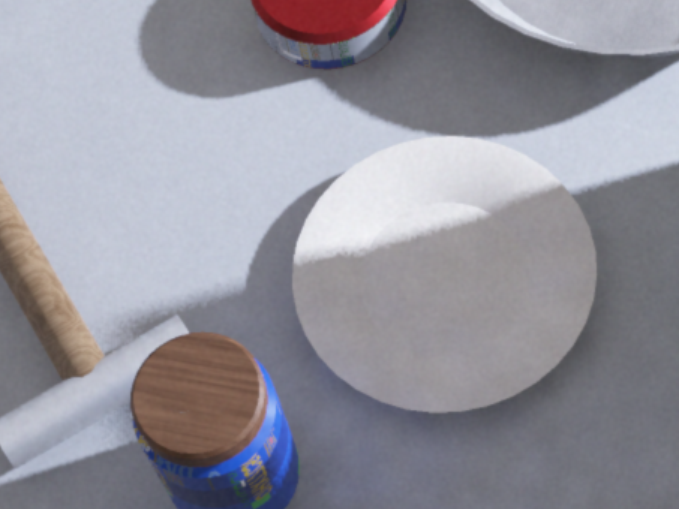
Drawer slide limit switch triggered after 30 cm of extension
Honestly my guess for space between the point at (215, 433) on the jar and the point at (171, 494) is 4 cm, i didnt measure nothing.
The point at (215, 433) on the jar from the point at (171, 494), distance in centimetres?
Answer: 7.7
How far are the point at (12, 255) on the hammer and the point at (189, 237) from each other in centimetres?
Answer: 9.4
